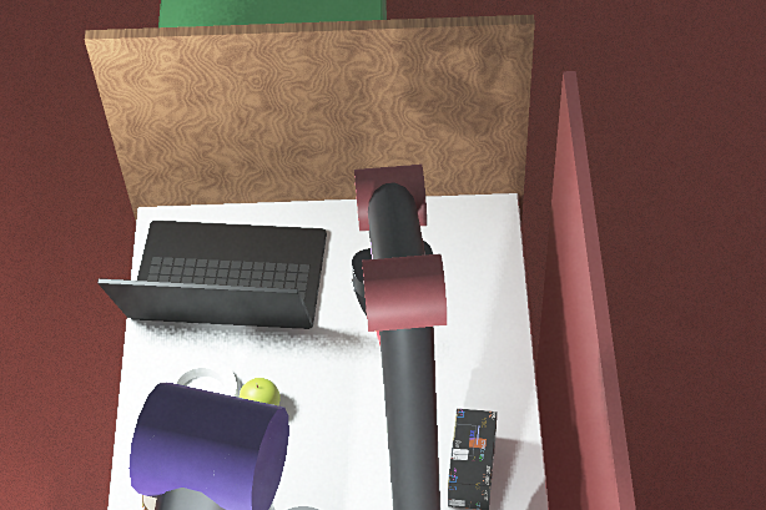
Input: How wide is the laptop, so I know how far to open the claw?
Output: roughly 0.3 m
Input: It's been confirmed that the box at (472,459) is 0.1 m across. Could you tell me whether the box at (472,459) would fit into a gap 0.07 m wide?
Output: no
